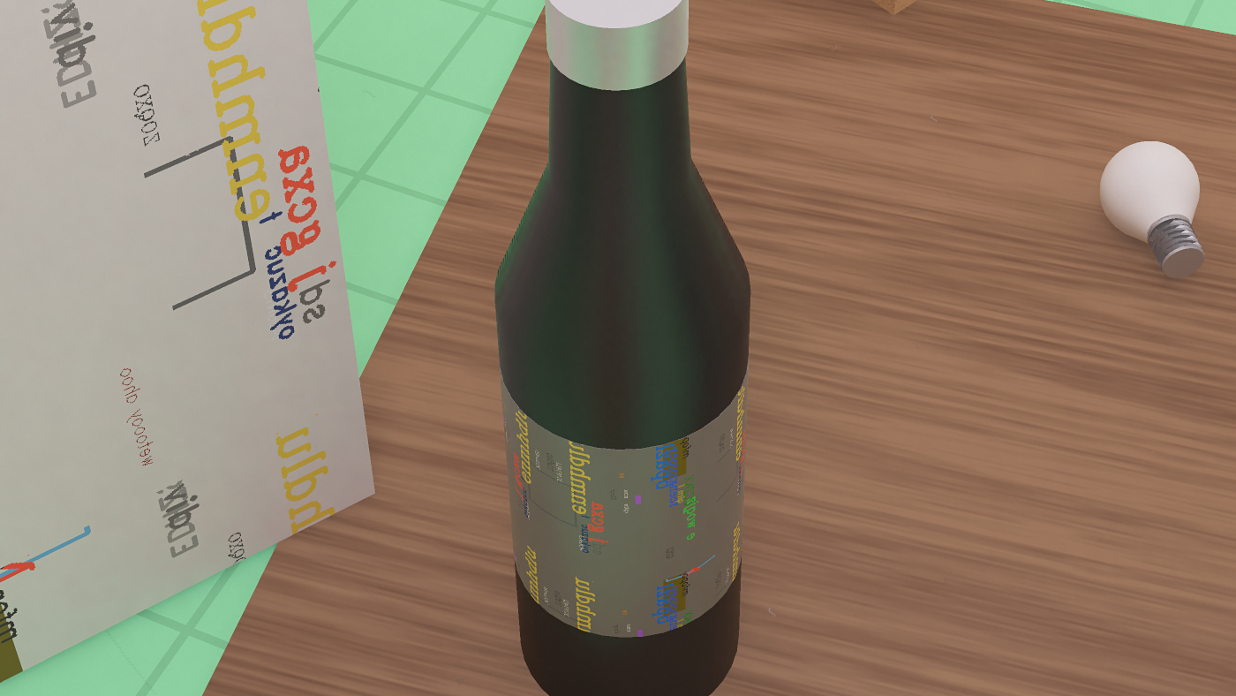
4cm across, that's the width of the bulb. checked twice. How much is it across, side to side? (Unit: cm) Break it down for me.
Actual size = 4.0 cm (as stated)
Answer: 4.0 cm
